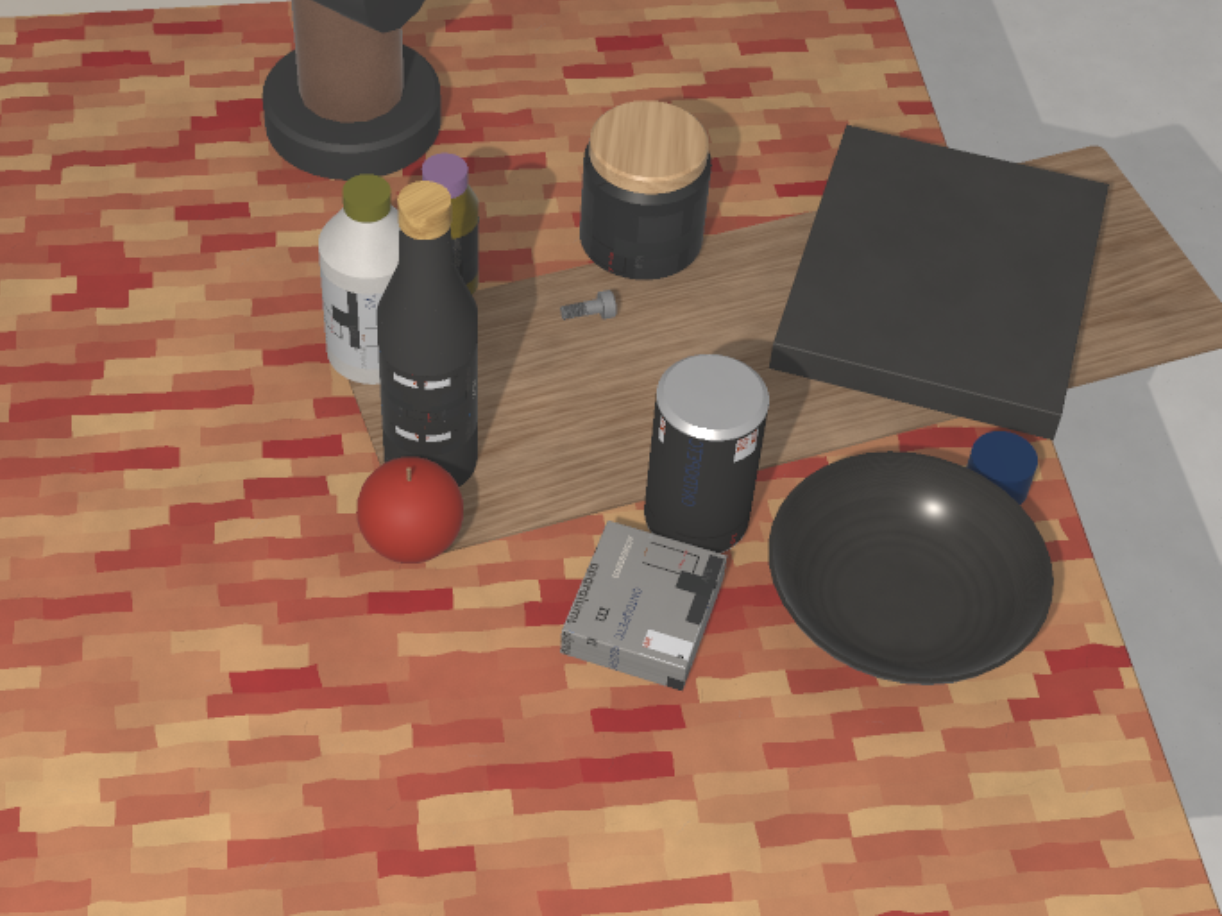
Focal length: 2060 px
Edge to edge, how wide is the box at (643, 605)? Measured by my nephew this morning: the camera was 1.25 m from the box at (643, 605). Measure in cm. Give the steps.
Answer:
Distance from the camera = 125.0 cm (from the question)
Edge pixels: (581, 583), (705, 624)
Apparent span = sqrt((705 - 581)^2 + (624 - 583)^2) = 131 px
True span = distance from the camera * apparent span / focal length = 125.0 * 131 / 2060 = 7.9 cm
